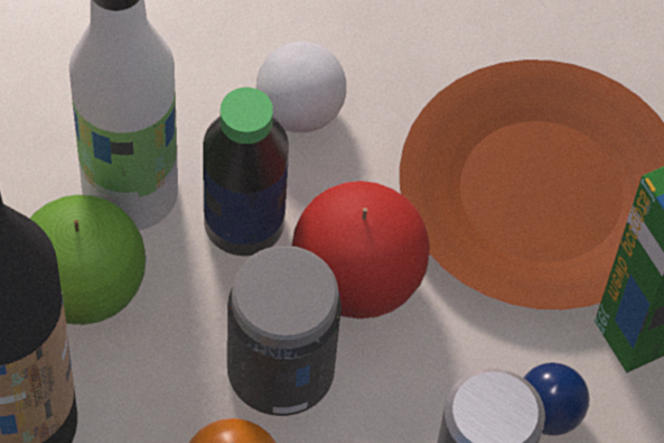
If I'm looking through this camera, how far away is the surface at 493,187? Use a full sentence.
Seen from the camera, the surface at 493,187 lies at a depth of 139 cm.
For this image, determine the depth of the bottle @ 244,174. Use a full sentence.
The bottle @ 244,174 has a depth from the camera of 128 cm.
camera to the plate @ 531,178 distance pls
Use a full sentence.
The camera sees the plate @ 531,178 at a depth of 140 cm.
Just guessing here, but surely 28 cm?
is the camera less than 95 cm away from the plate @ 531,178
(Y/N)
N
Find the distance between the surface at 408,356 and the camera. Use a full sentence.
The surface at 408,356 sits 134 cm from the camera.
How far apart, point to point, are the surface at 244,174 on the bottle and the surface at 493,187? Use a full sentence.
The vector from the surface at 244,174 on the bottle to the surface at 493,187 has a length of 19 cm.
